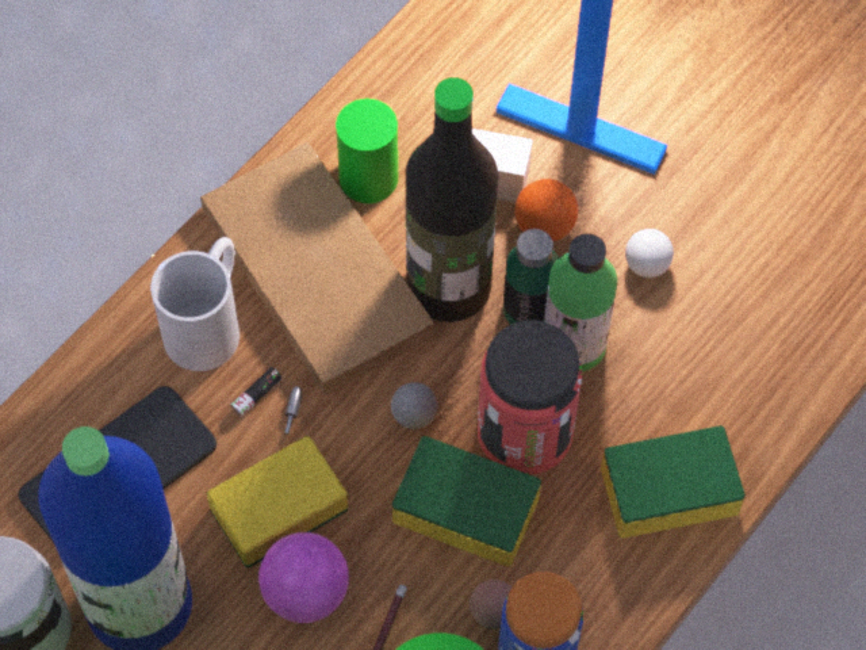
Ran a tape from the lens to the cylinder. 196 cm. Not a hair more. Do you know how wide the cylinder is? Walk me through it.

Depth = 196.0 cm (your figure)
Endpoints: (338, 151), (397, 150)
Apparent span = sqrt((397 - 338)^2 + (151 - 150)^2) = 59 px
Focal length ≈ 2040 px
Physical span = depth * apparent span / focal length = 196.0 * 59 / 2040 = 5.7 cm
